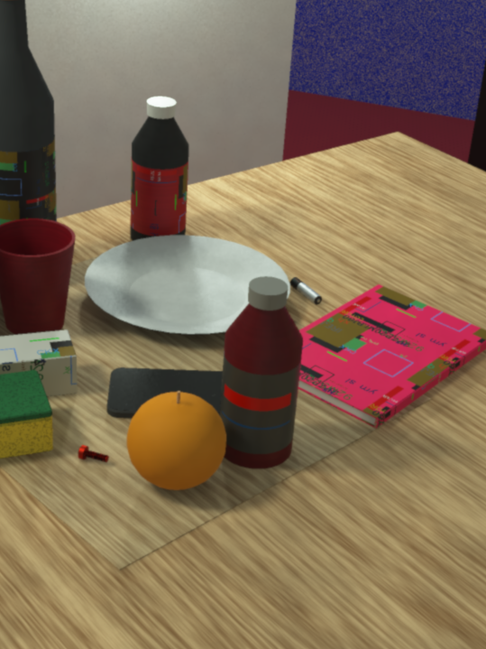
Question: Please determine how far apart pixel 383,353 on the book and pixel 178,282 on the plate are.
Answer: Roughly 235 millimeters in a straight line.

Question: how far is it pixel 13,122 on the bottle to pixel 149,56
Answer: Approximately 570 millimeters.

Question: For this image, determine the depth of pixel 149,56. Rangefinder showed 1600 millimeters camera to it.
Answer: 1600 millimeters, going by the figure you gave.

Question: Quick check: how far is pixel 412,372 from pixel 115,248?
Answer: Straight line: 347 millimeters.

